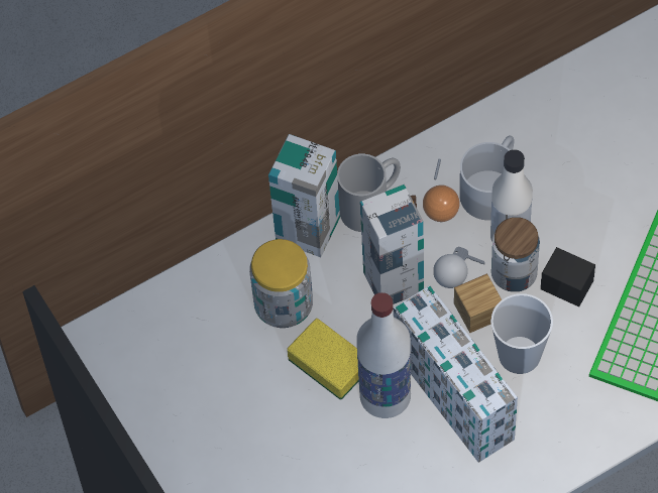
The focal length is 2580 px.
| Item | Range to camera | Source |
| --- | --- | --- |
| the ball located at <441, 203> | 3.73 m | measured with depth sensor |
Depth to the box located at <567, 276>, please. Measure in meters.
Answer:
3.66
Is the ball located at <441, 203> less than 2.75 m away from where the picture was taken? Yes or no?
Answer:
no
